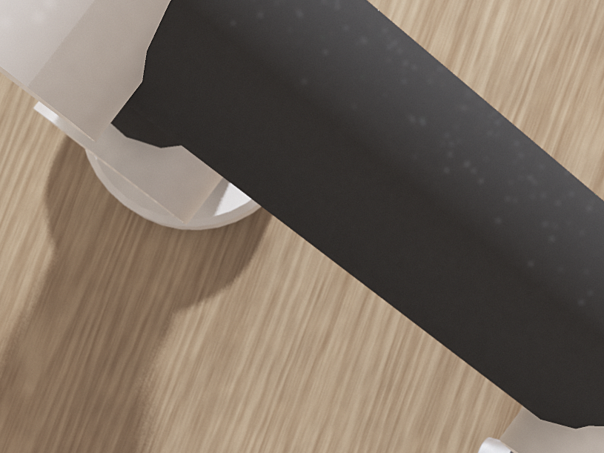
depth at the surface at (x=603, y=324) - 58.1 centimeters
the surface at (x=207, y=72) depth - 52.6 centimeters
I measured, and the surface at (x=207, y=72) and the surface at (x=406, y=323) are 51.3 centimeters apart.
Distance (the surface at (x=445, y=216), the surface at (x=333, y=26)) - 6.9 centimeters
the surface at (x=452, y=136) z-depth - 55.5 centimeters
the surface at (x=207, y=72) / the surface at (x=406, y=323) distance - 51.3 centimeters
